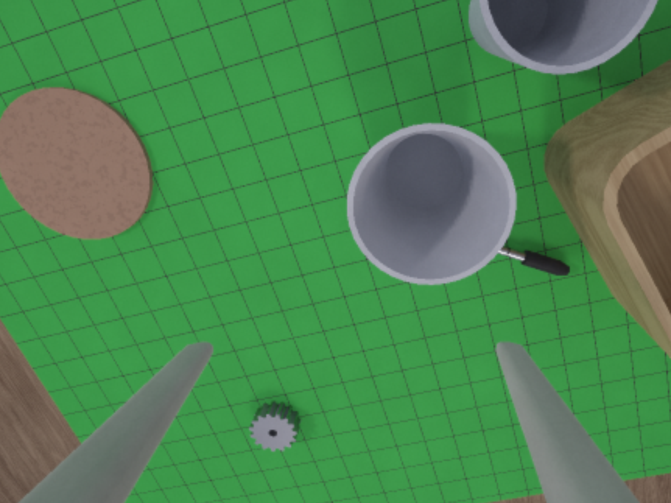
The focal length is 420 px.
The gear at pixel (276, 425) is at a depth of 36 cm.
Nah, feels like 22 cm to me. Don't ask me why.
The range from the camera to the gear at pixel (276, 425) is 36 cm.
